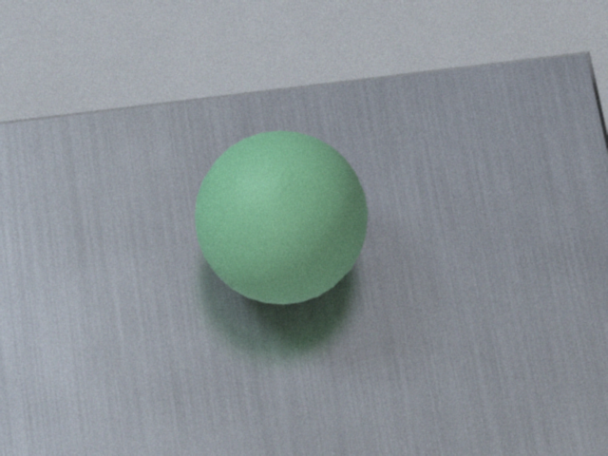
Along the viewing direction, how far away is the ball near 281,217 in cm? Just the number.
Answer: 77
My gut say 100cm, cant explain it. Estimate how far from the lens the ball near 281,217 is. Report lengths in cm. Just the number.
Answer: 77
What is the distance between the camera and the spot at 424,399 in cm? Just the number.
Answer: 80.5
